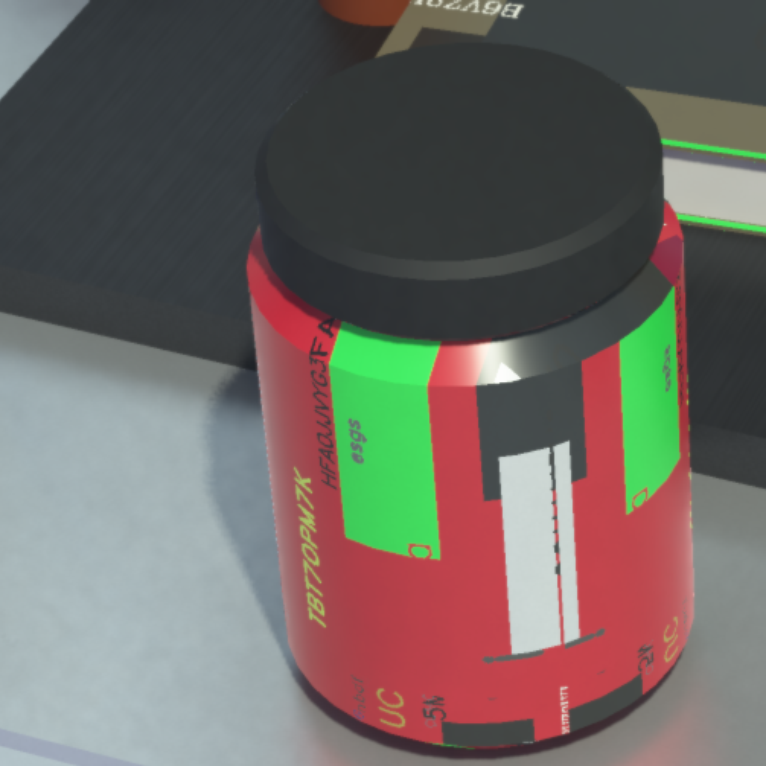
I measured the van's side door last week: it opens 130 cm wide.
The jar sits 65 cm from the camera.
